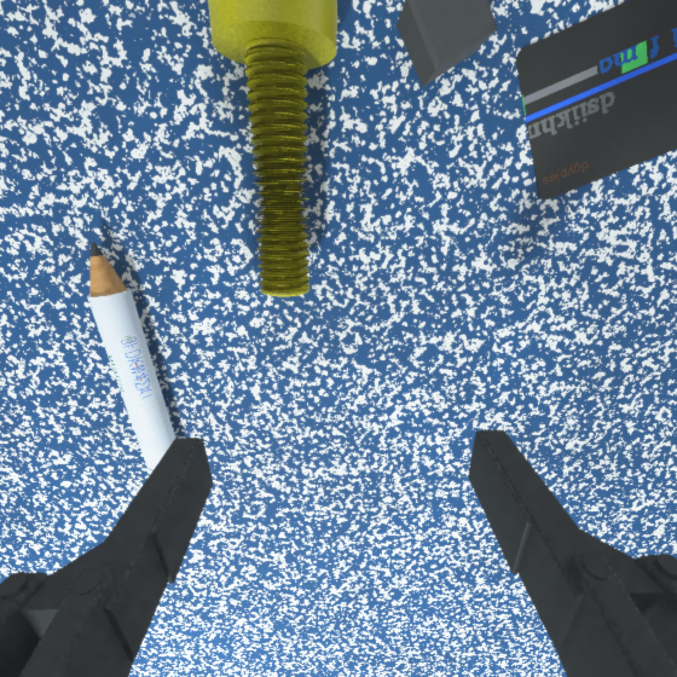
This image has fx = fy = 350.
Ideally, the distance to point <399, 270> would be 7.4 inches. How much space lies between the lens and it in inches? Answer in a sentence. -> Point <399, 270> sits 6 inches from the camera.
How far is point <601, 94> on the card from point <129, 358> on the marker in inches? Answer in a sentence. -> Taking depth into account, point <601, 94> on the card and point <129, 358> on the marker are 8.4 inches apart.
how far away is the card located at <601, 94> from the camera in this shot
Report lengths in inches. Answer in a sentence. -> The card located at <601, 94> has a depth from the camera of 5.1 inches.
